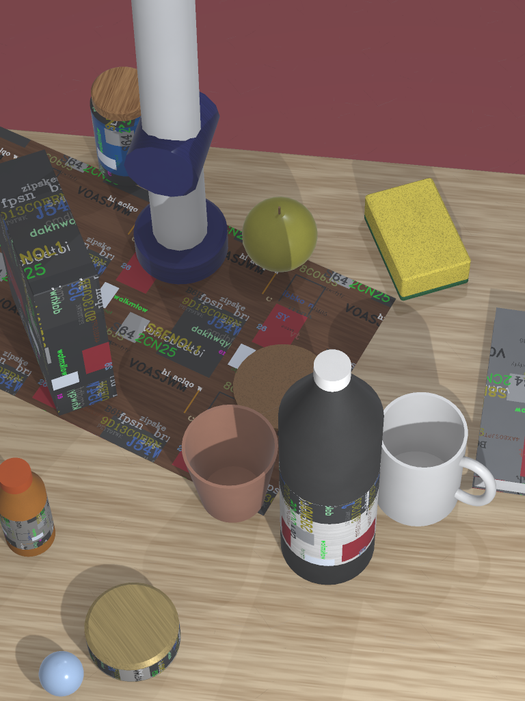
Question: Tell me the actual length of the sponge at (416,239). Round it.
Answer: Maybe 12 cm.

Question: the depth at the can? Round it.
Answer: Close to 166 cm.

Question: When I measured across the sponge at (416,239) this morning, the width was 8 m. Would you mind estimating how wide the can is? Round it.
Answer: Approximately 8 cm.

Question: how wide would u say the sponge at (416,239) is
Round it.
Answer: 8 m can't be right. It looks like about 8 cm.

